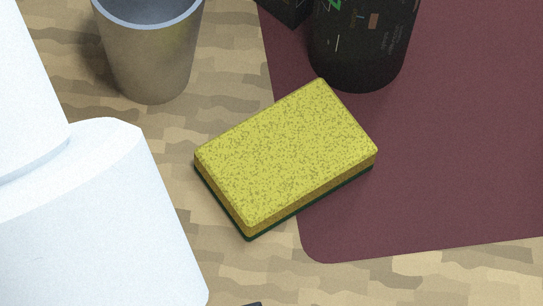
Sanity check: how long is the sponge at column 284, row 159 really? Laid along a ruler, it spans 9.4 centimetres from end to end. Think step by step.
Actual size ≈ 9.4 cm (your figure)
Answer: 9.4 cm
